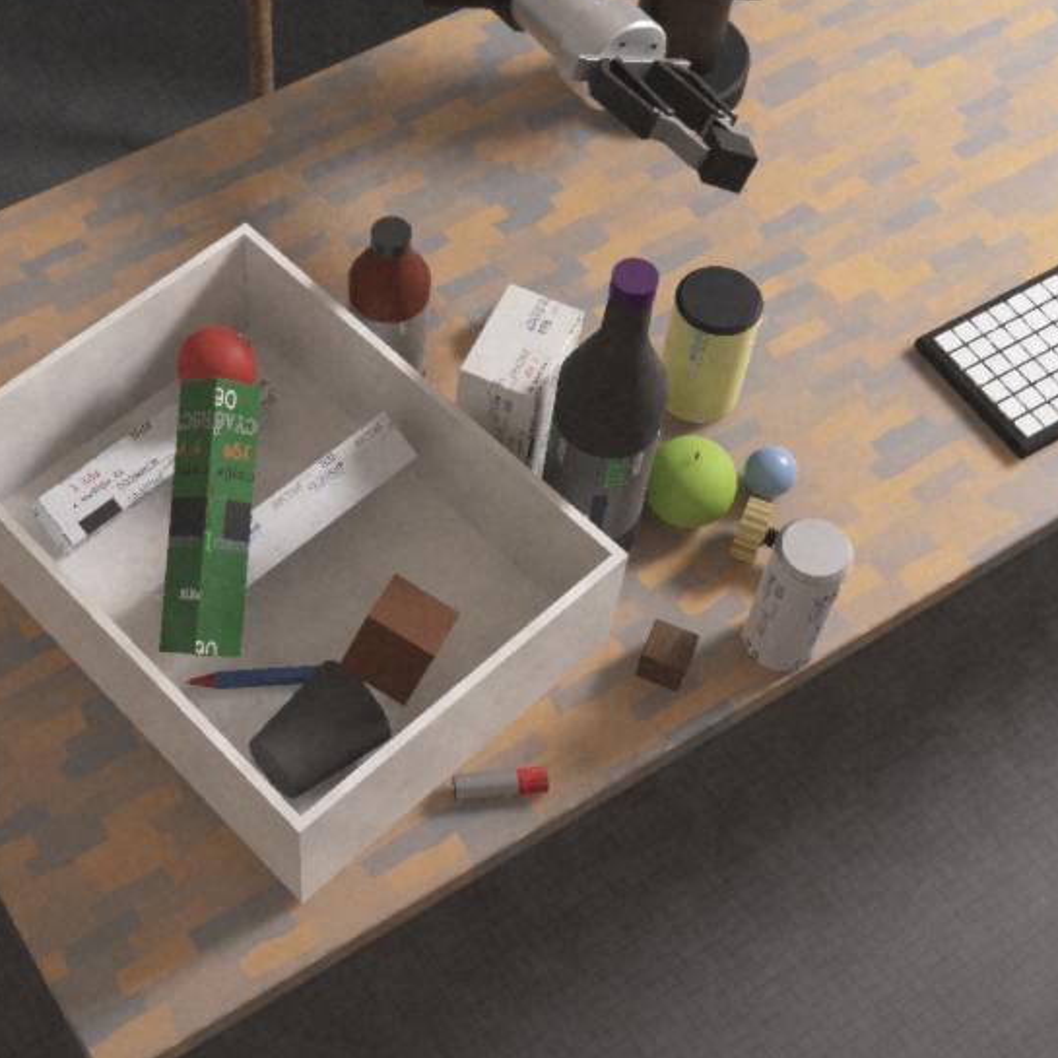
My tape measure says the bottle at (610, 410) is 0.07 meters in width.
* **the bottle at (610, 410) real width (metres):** 0.07
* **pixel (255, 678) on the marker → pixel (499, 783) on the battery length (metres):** 0.18
